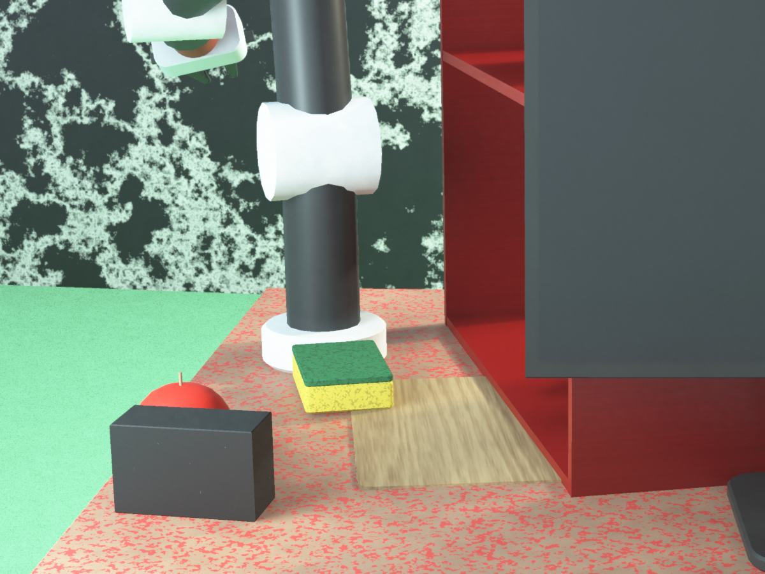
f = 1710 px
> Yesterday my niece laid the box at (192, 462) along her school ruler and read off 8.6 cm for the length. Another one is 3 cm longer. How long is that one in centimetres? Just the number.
11.6
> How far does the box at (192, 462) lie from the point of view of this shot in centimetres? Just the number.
89.6
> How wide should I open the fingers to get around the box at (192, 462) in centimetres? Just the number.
5.9
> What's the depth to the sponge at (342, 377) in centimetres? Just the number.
106.7
